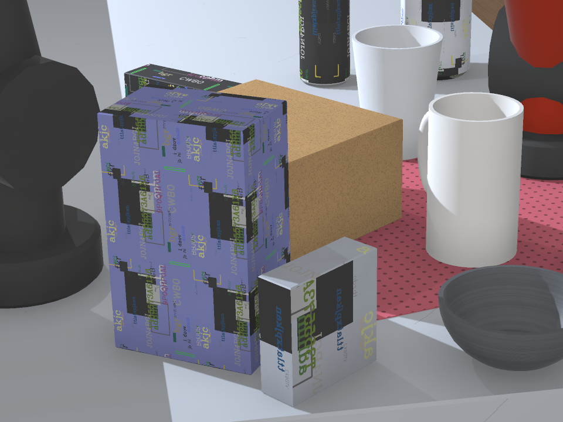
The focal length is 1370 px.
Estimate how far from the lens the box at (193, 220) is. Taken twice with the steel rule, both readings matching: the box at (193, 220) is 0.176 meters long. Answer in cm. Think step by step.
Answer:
Actual span ≈ 17.6 cm (your figure)
Edge pixels: (191, 89), (197, 363)
Span in pixels = √((197 − 191)² + (363 − 89)²) = 274 px
Depth = focal length × actual span ÷ span in pixels = 1370 × 17.6 ÷ 274 = 88.0 cm
